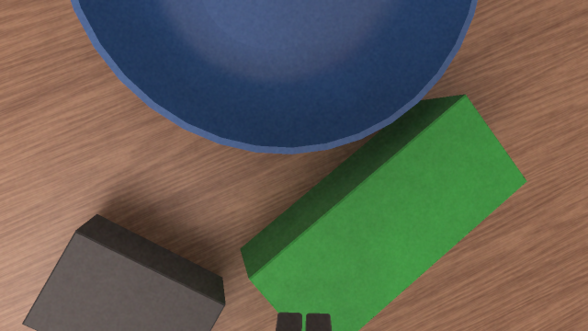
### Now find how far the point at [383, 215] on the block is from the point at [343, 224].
0.8 inches.

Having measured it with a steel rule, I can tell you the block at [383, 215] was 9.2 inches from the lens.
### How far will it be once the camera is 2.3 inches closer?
6.9 inches.

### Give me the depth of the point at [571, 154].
12.4 inches.

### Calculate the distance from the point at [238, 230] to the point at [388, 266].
3.6 inches.

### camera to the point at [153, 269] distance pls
9.1 inches.

